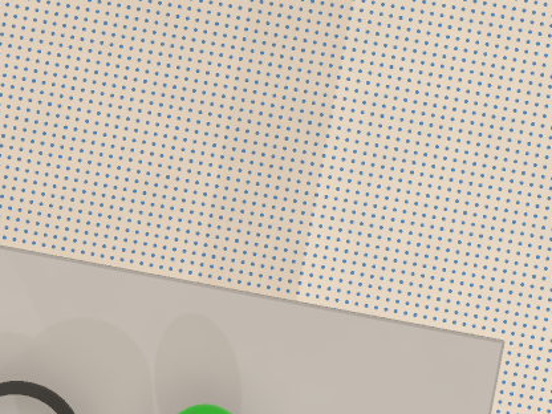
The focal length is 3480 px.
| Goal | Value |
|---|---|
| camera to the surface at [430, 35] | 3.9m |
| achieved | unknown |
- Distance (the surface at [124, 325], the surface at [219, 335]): 0.07m
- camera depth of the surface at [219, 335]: 2.36m
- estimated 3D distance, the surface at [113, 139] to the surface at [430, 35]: 0.31m
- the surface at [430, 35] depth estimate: 3.2m
